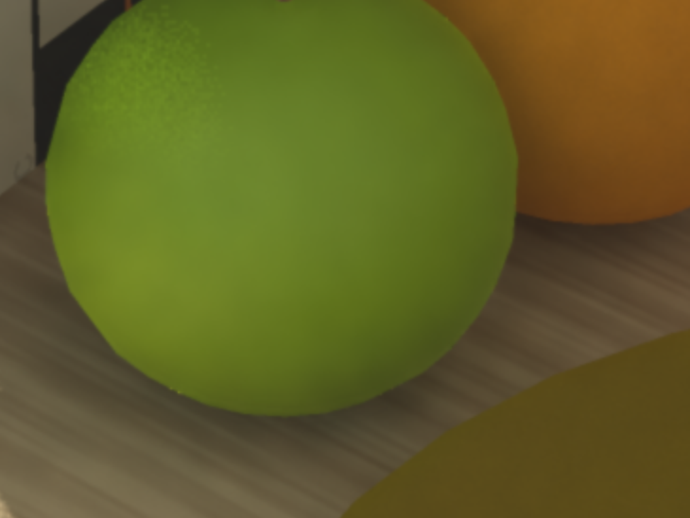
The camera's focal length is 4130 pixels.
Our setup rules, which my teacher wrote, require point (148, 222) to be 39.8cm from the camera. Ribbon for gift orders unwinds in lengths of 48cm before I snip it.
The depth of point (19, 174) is 61cm.
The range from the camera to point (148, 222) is 53.1cm.
